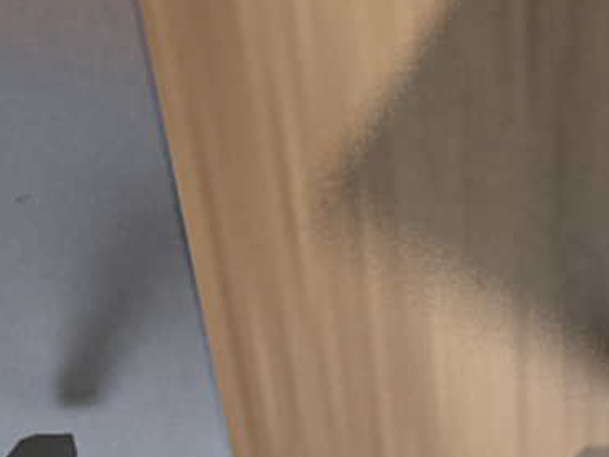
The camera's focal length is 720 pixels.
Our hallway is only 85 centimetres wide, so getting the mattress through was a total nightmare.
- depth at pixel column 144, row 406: 10 centimetres.
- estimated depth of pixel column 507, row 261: 9 centimetres.
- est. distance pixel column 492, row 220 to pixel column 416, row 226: 1 centimetre.
